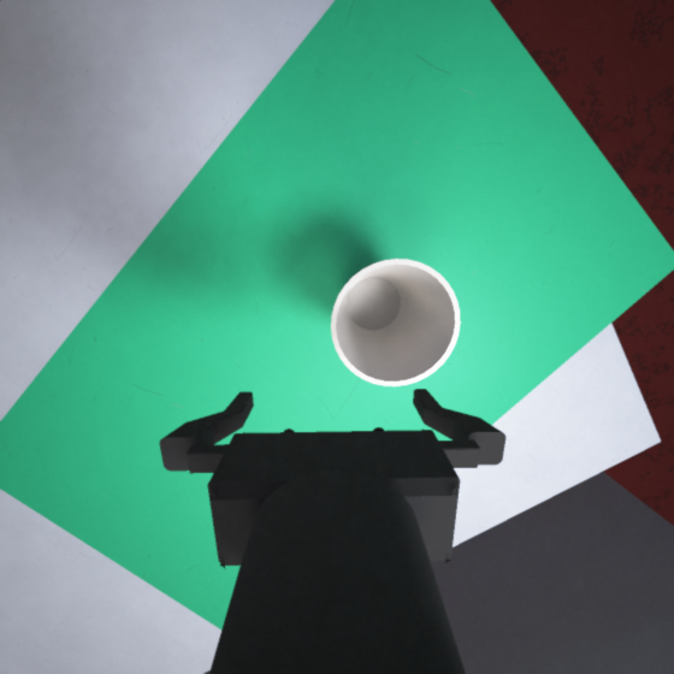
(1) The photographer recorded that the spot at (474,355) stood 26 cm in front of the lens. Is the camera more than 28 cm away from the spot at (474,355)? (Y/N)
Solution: N
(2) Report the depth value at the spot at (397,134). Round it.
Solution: 22 cm
